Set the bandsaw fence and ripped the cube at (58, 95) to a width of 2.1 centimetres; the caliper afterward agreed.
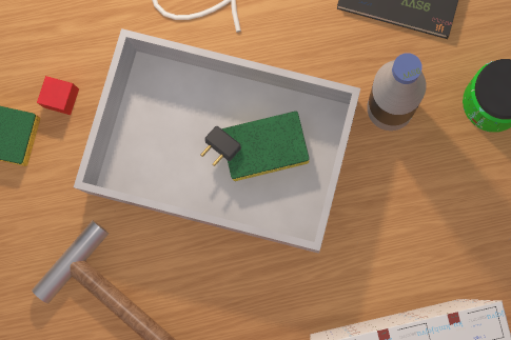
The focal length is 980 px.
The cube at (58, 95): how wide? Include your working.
Physical span ≈ 2.1 cm (your figure)
Answer: 2.1 cm
